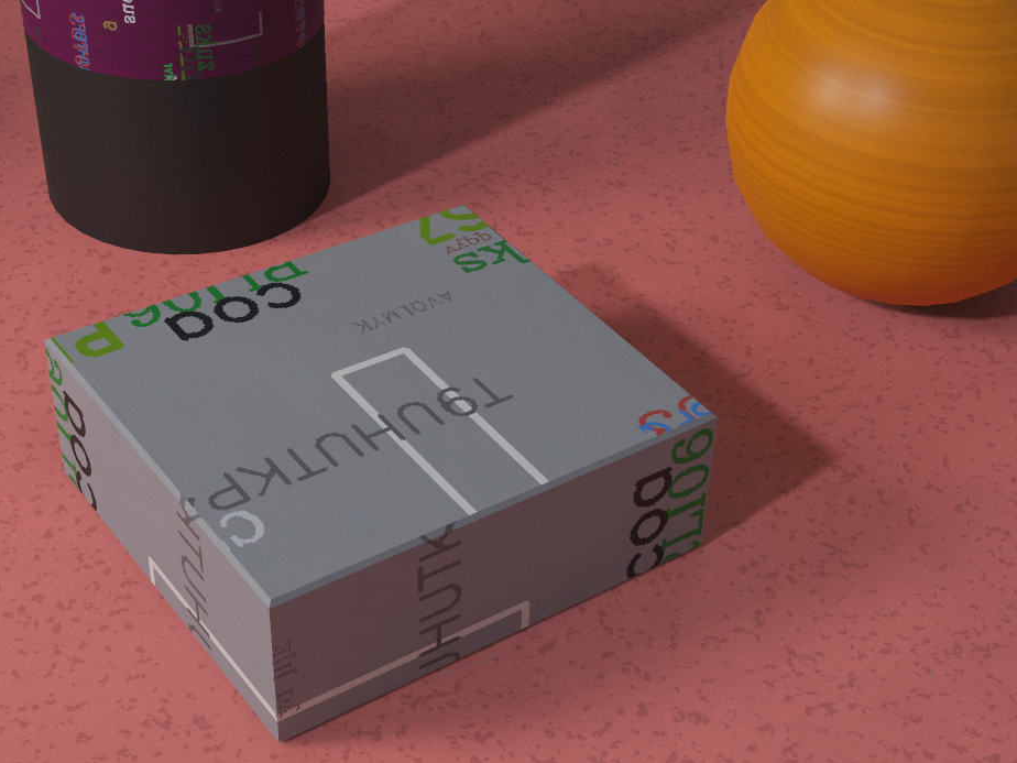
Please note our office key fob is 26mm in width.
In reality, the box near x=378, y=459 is 89mm wide.
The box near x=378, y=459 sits 298mm from the camera.
